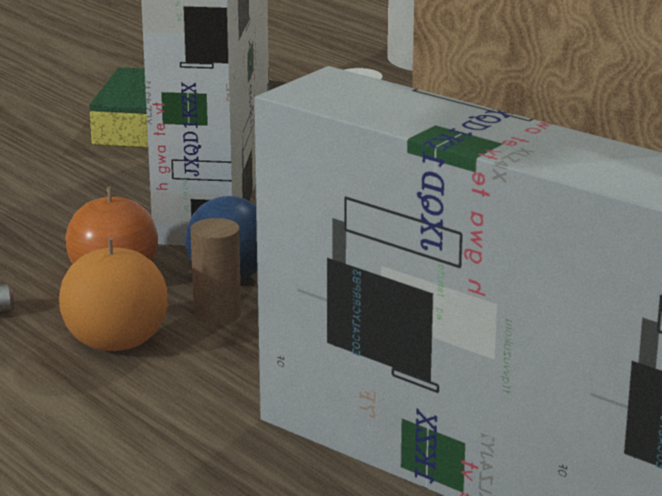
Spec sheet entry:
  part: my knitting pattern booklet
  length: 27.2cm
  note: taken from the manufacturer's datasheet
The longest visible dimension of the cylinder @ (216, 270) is 6.7cm.
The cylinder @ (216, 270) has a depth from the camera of 108.5cm.
